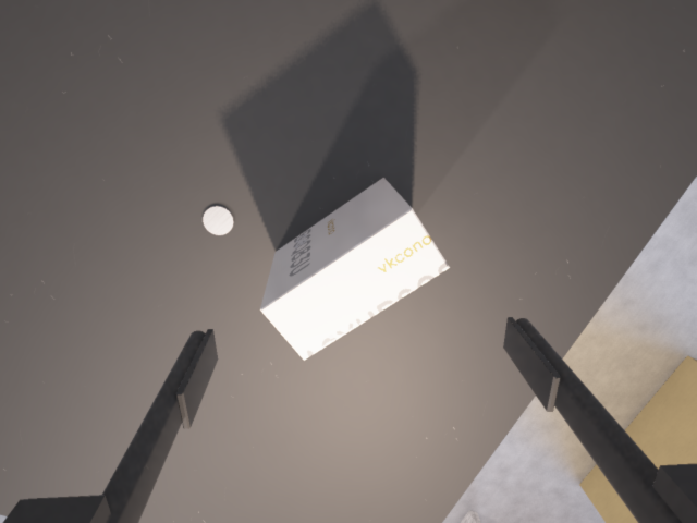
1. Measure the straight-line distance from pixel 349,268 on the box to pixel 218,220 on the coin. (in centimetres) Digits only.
11.6
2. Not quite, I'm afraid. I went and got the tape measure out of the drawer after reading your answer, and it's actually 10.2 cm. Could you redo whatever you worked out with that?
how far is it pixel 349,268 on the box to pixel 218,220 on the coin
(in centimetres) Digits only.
10.2
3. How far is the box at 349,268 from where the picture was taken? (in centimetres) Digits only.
17.9
